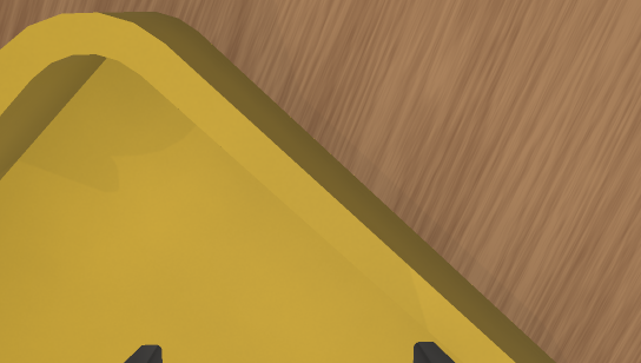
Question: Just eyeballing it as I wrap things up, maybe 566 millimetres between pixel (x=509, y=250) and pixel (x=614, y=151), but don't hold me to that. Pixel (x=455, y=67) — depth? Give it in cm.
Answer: 18.2

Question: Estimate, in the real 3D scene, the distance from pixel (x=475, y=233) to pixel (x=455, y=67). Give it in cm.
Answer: 5

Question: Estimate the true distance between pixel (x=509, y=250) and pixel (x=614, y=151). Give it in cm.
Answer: 4.1

